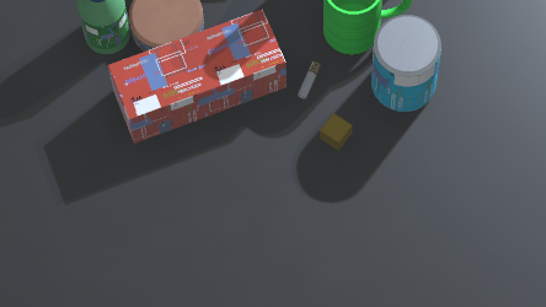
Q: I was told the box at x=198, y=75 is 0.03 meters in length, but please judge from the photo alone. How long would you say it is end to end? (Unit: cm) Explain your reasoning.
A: Distance ≈ 220.3 cm
Opposite edges: (120, 104), (279, 45)
Apparent span = sqrt((279 - 120)^2 + (104 - 45)^2) = 170 px
Focal length ≈ 2000 px
True span = distance * apparent span / focal length = 220.3 * 170 / 2000 = 18.7 cm
